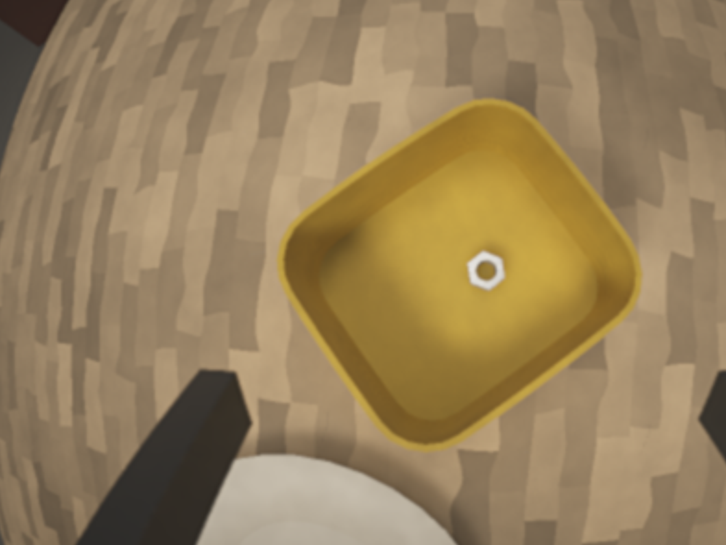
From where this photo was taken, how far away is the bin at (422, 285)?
0.205 m.
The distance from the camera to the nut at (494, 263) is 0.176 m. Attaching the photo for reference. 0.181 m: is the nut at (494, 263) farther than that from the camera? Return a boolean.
False
